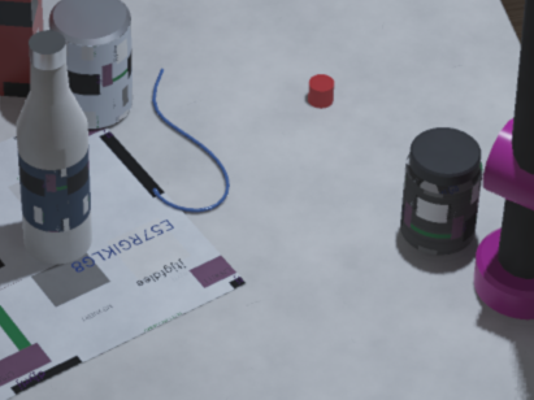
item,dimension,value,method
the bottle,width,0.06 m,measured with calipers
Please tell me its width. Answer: 0.06 m
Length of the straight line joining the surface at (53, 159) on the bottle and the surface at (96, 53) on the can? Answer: roughly 0.18 m
